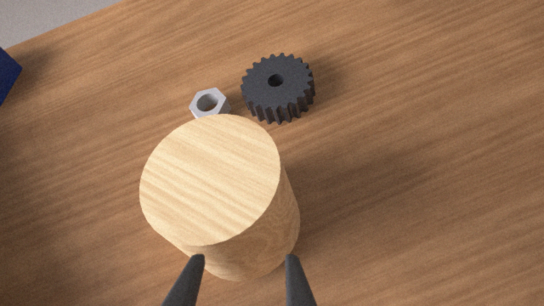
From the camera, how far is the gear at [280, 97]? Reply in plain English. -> Relative to the camera, the gear at [280, 97] sits at a depth of 8.4 in.
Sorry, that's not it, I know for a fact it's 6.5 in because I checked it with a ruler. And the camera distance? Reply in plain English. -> The distance from the camera to the gear at [280, 97] is 6.5 in.
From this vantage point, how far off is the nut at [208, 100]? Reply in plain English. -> The camera is separated from the nut at [208, 100] by 7.2 in.
